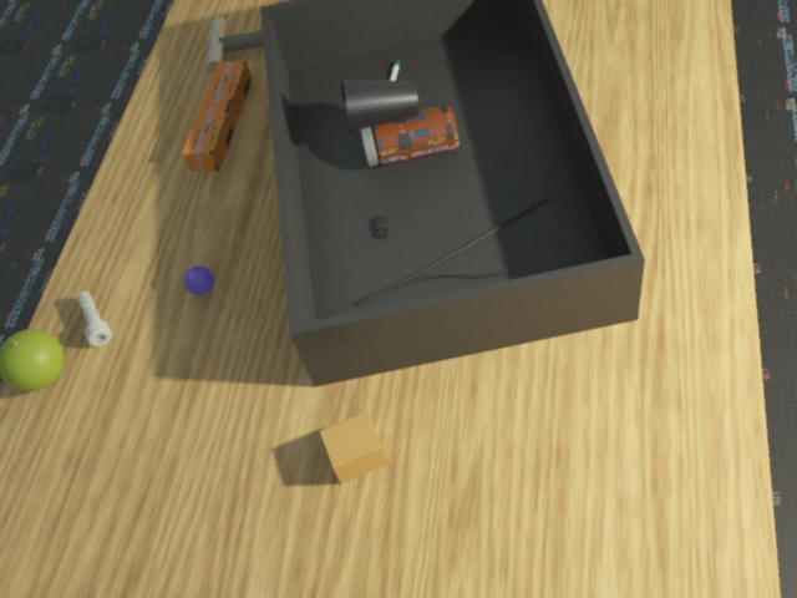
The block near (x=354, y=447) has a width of 5.6 centimetres.
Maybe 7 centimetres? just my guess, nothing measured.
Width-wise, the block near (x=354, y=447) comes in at 5.6 centimetres.
